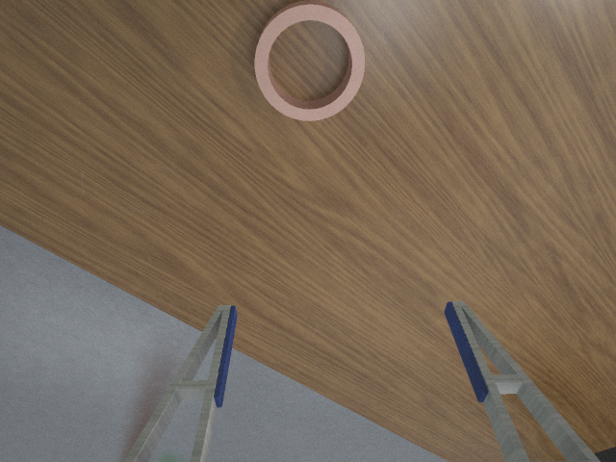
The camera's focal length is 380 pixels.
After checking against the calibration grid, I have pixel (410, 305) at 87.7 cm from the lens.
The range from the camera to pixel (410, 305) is 87.7 cm.
